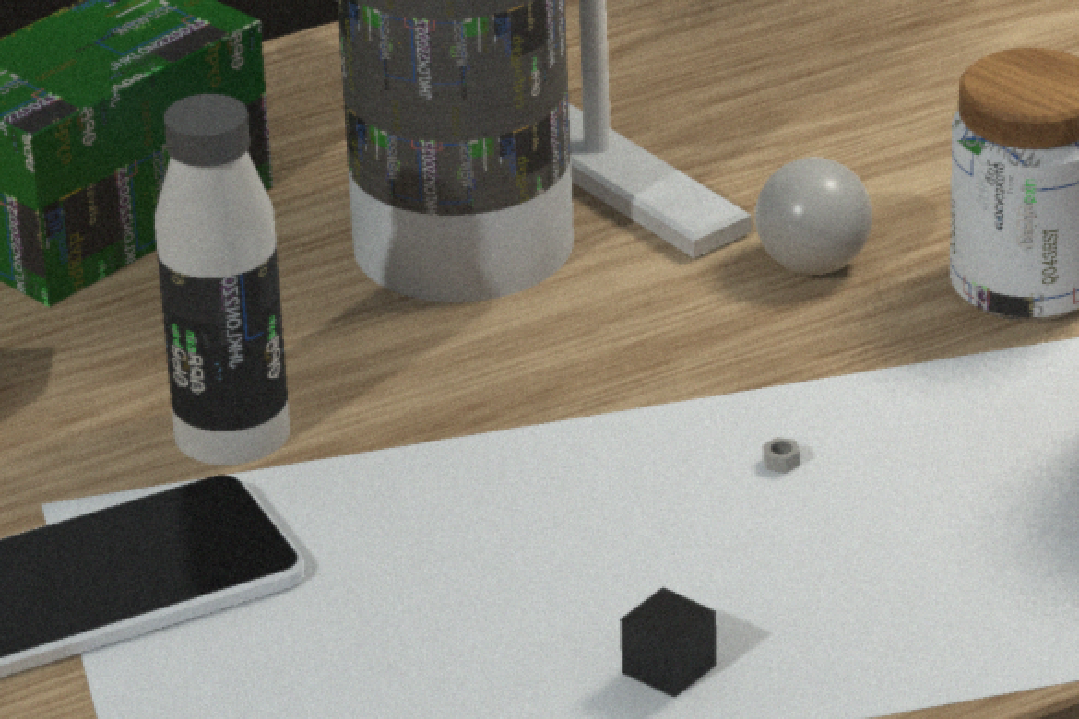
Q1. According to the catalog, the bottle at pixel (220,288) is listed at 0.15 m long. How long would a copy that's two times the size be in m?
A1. That would be 0.3 m.

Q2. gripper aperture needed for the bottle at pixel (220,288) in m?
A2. 0.04 m

